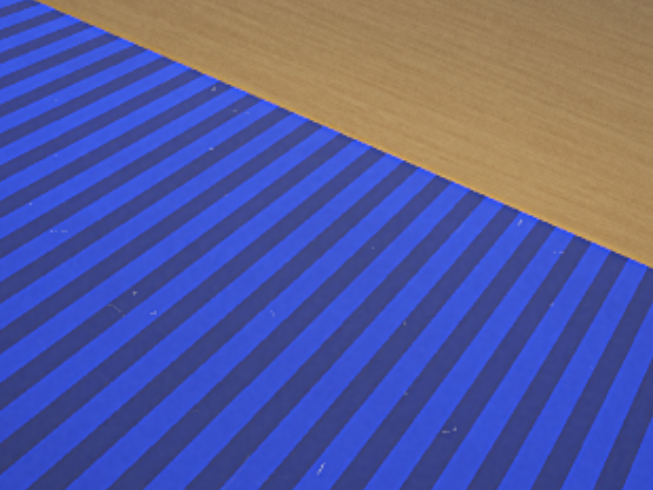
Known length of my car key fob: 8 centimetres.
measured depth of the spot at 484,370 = 30 centimetres
